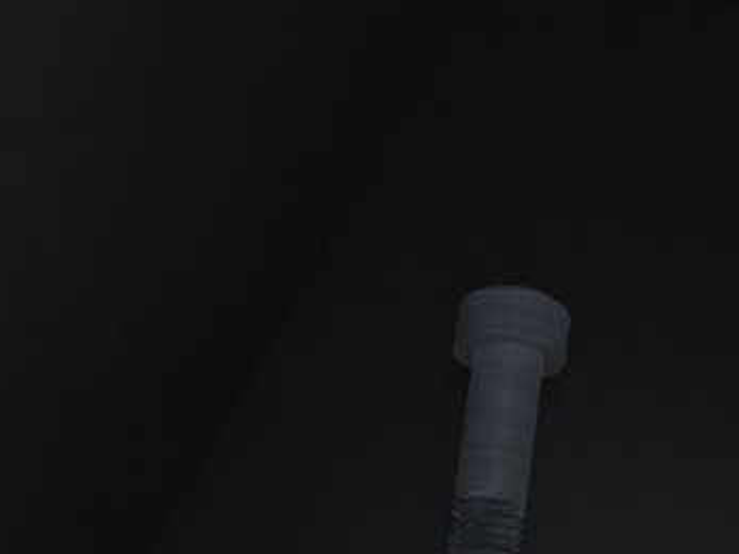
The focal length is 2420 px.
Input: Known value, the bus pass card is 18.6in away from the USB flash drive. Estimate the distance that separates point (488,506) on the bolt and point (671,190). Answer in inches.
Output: 2.9
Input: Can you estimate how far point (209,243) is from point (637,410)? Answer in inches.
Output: 3.4
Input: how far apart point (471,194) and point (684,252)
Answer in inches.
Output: 1.5
